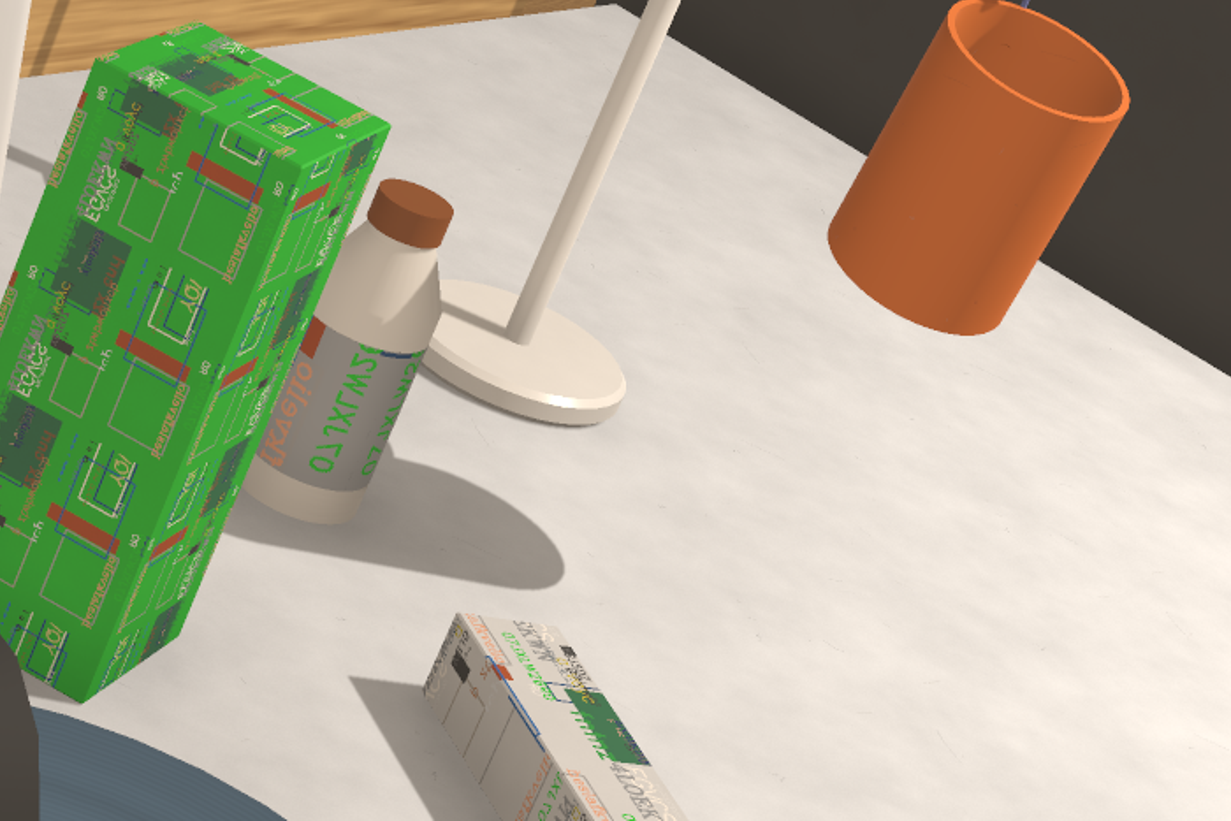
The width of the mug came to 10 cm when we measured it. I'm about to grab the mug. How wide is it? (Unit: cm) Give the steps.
Actual size: about 10.0 cm (your figure)
So the width is 10.0 cm.
